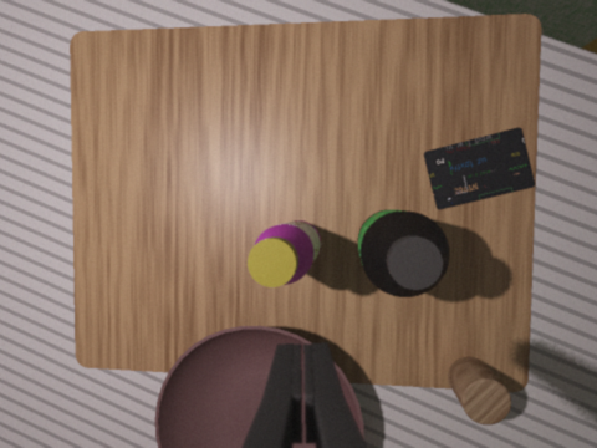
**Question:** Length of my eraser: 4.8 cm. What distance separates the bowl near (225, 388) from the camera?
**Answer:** Approximately 38.7 cm.

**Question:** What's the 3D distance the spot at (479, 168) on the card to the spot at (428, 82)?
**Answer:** Approximately 8.9 cm.

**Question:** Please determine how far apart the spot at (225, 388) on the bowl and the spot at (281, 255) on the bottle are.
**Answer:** Approximately 20.9 cm.

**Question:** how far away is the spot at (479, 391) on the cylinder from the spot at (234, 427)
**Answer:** Approximately 22.7 cm.

